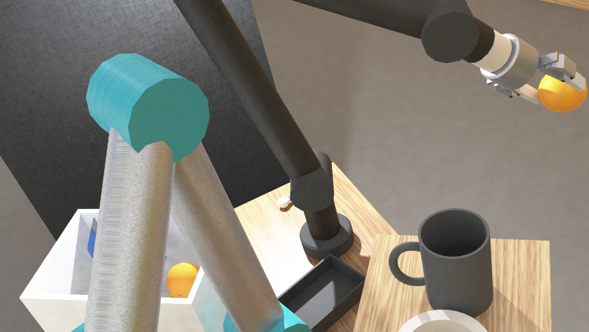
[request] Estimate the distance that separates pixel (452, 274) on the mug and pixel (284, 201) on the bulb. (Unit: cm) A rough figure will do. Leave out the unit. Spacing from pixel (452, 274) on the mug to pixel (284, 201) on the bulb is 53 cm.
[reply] 53
